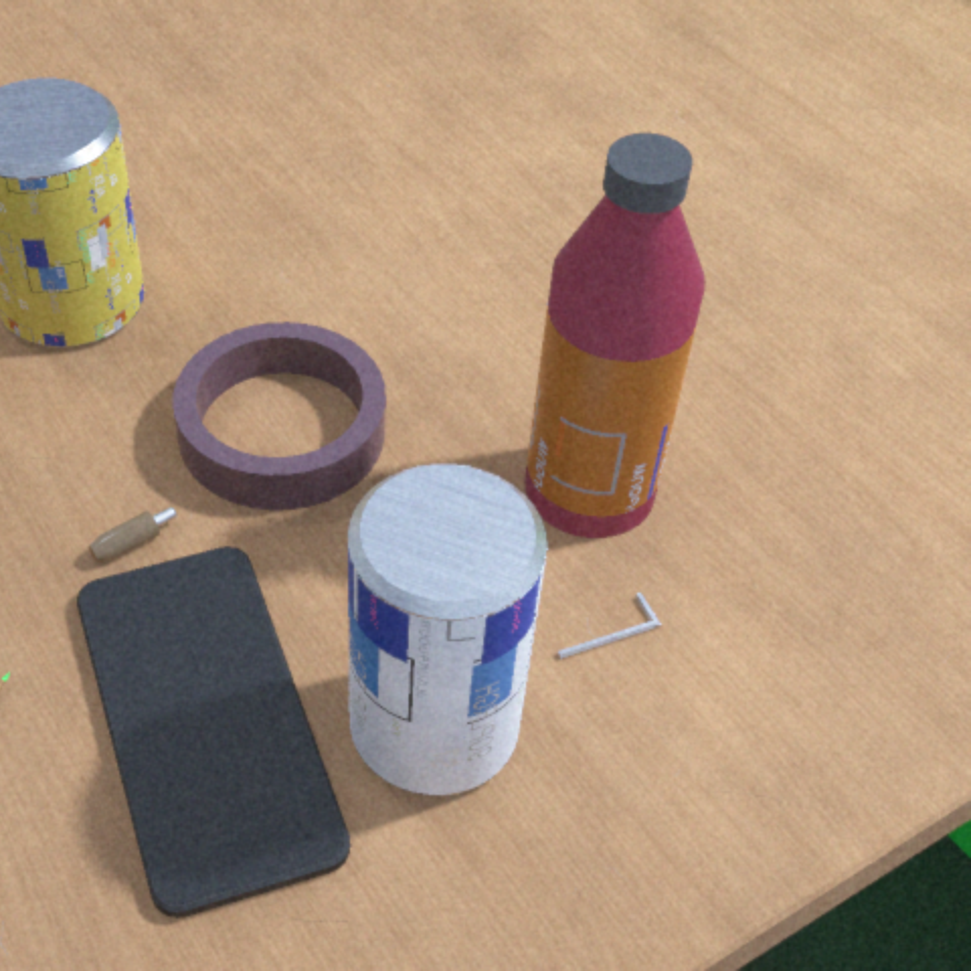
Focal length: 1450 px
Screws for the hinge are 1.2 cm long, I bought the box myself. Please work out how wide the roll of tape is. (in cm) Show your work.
Distance ≈ 65.1 cm
Edges: (174, 415), (385, 415)
Span in pixels = 385 − 174 = 211 px
Real span = distance × span in pixels / focal length = 65.1 × 211 / 1450 = 9.5 cm
